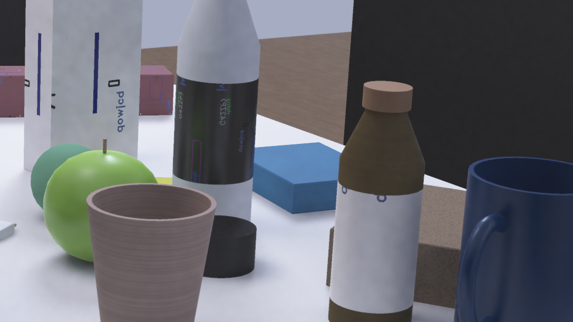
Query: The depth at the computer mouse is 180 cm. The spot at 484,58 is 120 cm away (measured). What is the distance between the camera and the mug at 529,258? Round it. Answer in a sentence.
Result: Relative to the camera, the mug at 529,258 sits at a depth of 62 cm.
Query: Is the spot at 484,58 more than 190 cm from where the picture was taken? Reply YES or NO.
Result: NO.
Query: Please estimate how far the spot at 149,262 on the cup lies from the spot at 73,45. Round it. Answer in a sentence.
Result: In the real scene, the spot at 149,262 on the cup and the spot at 73,45 are separated by 28 cm, point to point.
